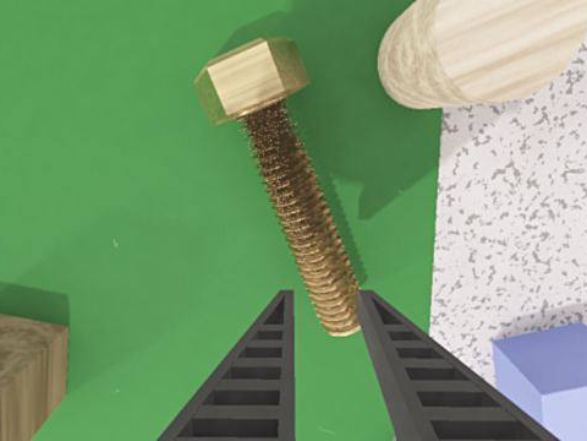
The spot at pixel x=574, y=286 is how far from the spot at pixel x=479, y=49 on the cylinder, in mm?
129 millimeters
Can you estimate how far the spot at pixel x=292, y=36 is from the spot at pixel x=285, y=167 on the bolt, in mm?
49 millimeters
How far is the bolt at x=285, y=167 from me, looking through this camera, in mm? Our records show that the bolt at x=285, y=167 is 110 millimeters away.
110 millimeters
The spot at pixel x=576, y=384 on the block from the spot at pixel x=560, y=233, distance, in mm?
58 millimeters
